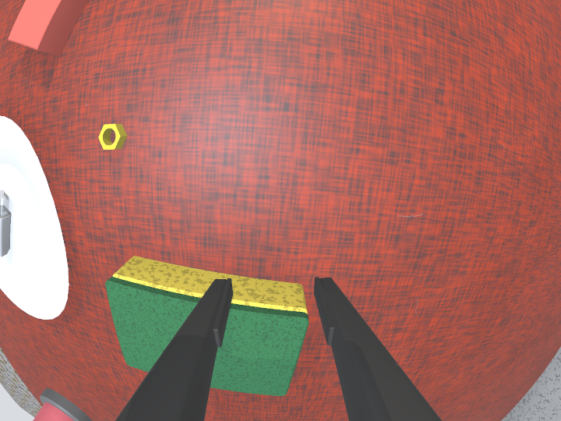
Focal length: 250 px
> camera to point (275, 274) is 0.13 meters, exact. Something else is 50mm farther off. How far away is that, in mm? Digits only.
180
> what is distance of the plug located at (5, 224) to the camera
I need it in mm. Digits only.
107
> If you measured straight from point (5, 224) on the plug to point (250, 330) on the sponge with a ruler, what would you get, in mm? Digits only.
193
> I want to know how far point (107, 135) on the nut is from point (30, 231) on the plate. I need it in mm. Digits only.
103
